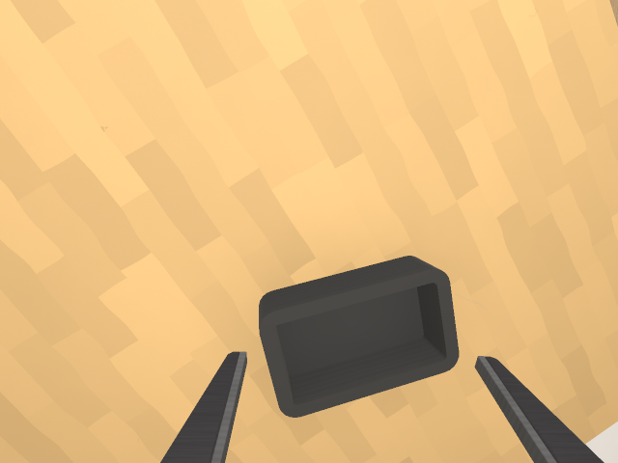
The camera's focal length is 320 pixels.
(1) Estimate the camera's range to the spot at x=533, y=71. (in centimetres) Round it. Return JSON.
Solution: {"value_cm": 17}
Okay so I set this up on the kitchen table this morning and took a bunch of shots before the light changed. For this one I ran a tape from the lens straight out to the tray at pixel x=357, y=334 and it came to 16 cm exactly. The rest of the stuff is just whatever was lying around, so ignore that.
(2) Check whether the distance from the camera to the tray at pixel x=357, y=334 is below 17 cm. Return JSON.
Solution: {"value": true}
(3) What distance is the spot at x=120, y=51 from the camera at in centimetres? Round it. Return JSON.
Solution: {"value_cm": 13}
